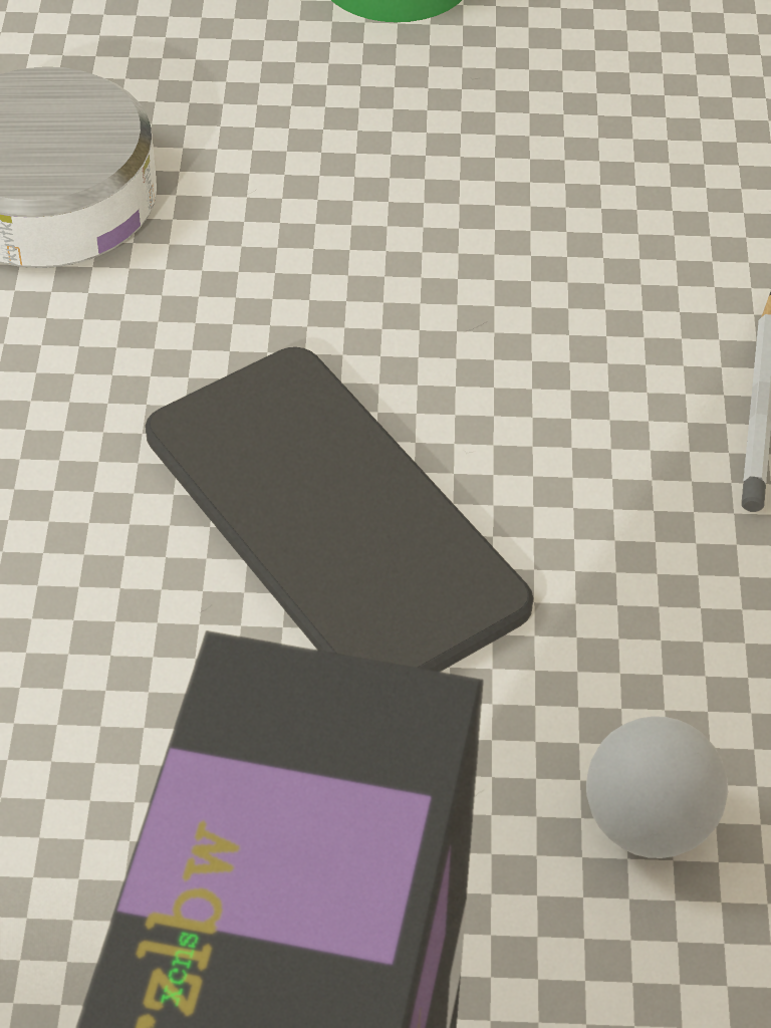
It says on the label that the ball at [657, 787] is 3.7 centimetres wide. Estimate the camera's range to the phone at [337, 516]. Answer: 65.9 centimetres
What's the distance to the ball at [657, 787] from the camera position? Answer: 56.7 centimetres
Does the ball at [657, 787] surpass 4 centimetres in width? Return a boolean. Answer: false
